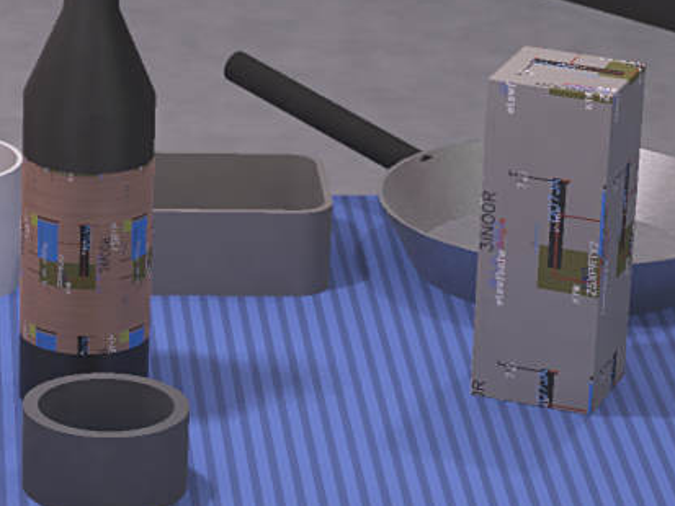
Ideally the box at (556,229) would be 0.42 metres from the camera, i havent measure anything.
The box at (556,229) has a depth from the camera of 2.37 metres.
